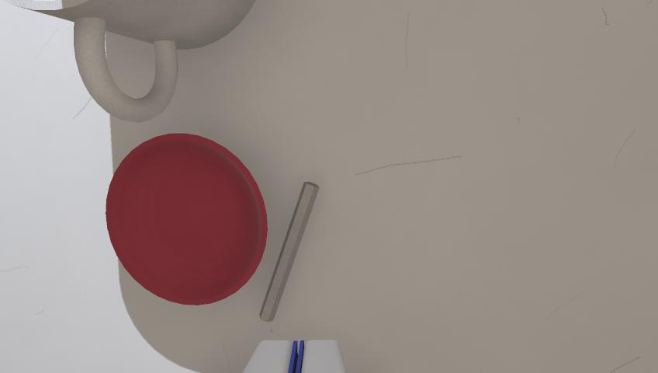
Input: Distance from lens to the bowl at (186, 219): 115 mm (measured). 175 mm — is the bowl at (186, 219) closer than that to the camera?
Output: Yes
